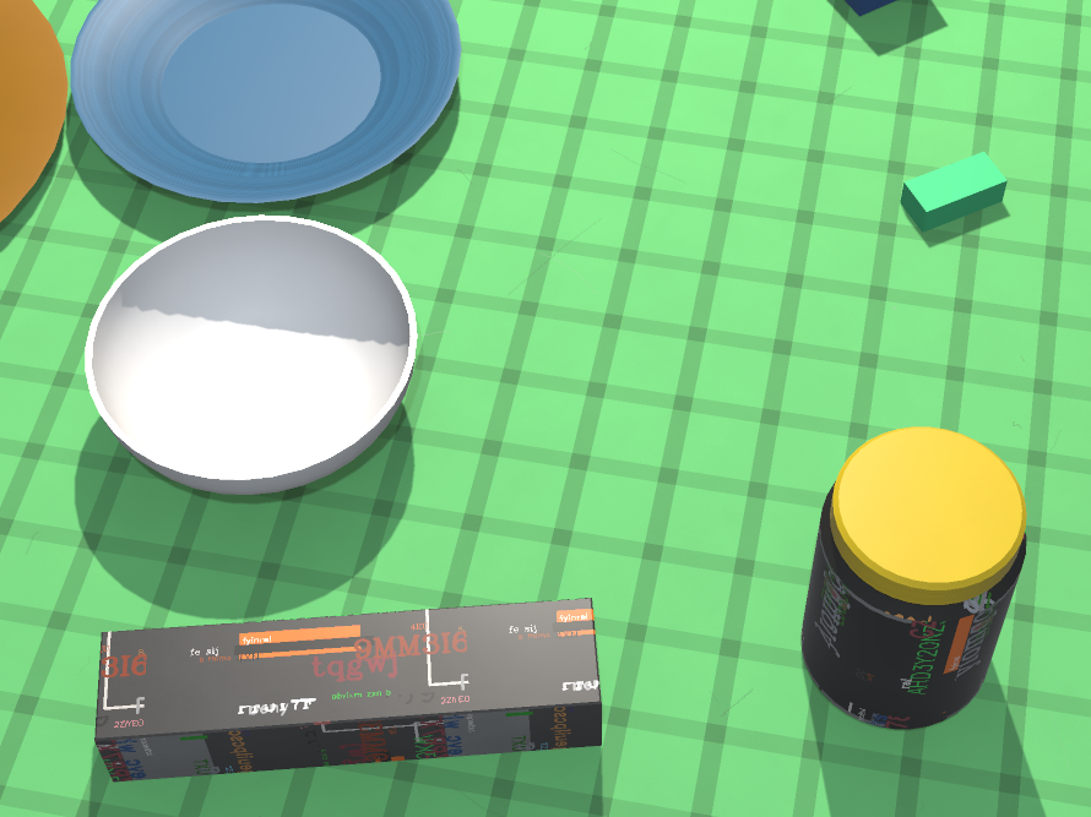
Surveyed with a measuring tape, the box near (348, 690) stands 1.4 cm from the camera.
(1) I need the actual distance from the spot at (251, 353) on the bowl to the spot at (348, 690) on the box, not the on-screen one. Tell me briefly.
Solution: I get 20.2 cm.
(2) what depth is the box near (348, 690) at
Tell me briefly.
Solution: About 80.6 cm, going by the photo. Is 1.4 cm a typo?
